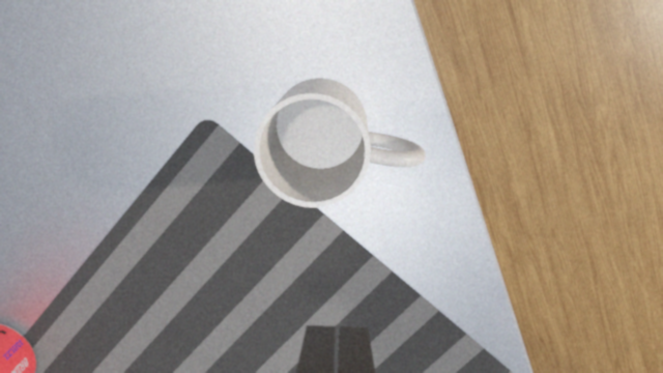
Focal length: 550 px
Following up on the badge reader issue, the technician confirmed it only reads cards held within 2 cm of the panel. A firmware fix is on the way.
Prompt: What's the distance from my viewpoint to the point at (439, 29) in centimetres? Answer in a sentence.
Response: Its depth is about 114 cm.

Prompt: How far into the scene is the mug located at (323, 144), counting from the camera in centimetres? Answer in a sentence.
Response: It's roughly 39 cm from the lens.

